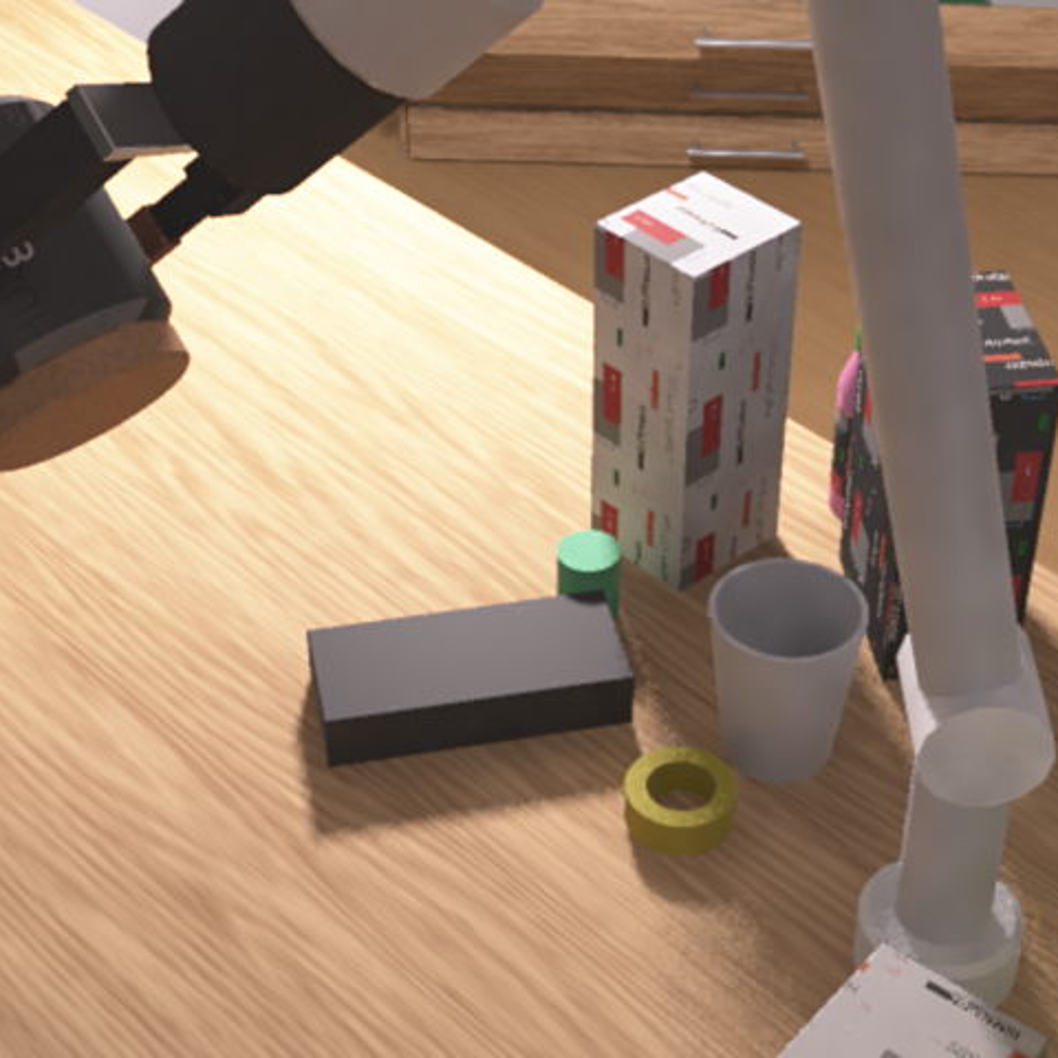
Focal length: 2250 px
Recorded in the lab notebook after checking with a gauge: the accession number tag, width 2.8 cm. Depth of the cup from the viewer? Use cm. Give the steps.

True size ≈ 6.1 cm
Edge pixels: (715, 670), (851, 670)
Size in pixels = 851 - 715 = 136 px
Distance = focal length * true size / size in pixels = 2250 * 6.1 / 136 = 100.9 cm
